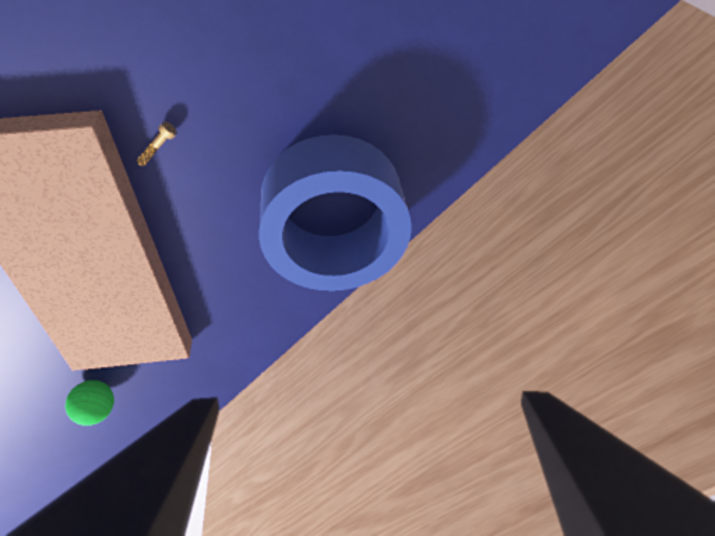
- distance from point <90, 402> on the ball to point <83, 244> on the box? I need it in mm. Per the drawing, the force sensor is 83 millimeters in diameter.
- 189 millimeters.
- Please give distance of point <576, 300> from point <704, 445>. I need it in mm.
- 216 millimeters.
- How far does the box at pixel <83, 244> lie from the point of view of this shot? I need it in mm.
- 378 millimeters.
